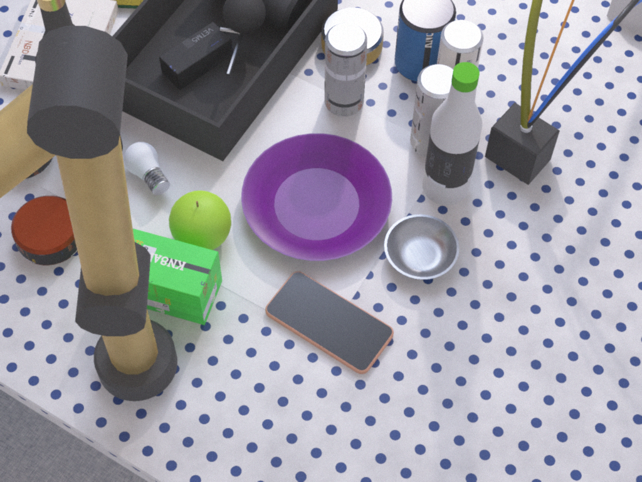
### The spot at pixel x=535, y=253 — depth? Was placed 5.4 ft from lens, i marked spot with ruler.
5.4 ft

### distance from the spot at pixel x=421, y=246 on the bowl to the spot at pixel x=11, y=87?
Approx. 2.2 ft

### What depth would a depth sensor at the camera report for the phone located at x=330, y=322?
Approx. 5.2 ft

